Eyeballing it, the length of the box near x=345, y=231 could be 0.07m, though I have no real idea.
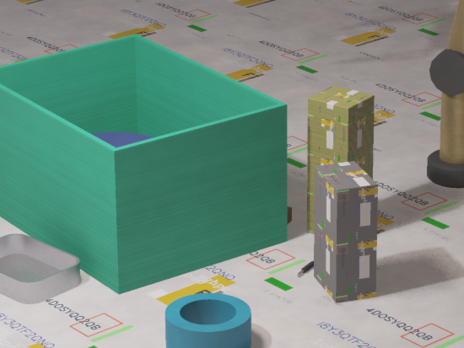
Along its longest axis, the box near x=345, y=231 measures 0.19m.
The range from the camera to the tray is 2.9m.
